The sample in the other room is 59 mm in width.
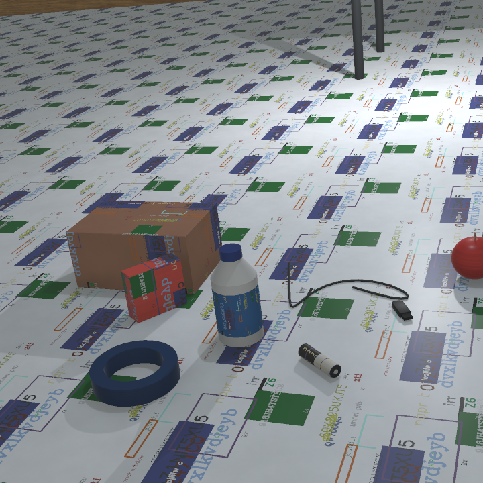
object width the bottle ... 60 mm
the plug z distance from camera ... 1056 mm
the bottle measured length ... 140 mm
